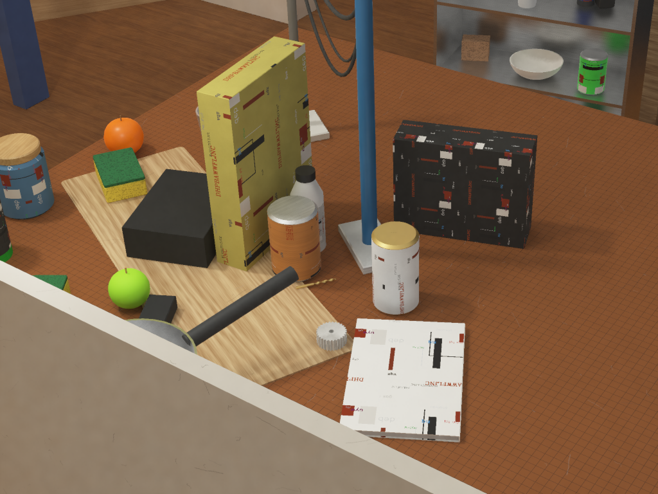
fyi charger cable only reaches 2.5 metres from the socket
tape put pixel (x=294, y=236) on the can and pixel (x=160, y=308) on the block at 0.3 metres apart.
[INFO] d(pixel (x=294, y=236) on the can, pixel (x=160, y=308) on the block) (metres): 0.3
